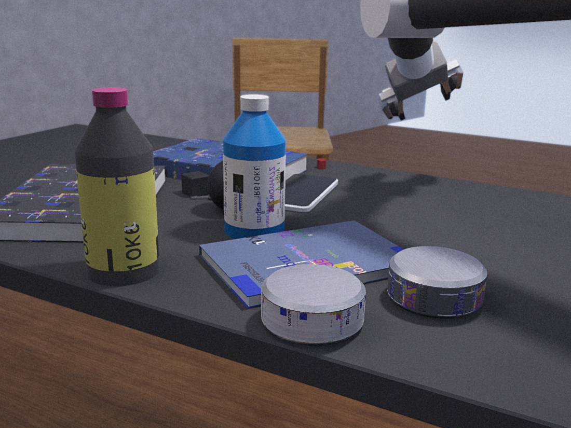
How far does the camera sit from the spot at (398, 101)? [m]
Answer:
0.829
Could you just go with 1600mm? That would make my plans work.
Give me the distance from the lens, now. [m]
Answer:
0.829
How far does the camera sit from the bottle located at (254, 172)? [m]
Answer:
0.655
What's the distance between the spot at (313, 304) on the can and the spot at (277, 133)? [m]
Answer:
0.254
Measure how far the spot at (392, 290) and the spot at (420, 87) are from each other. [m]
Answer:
0.35
